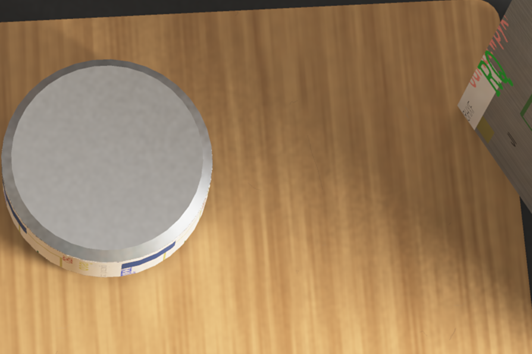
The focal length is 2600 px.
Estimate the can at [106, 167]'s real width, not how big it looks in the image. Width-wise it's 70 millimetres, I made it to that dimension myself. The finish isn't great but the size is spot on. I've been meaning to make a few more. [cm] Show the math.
True span ≈ 7.0 cm (given)
No estimate is needed, so the answer is 7.0 cm.
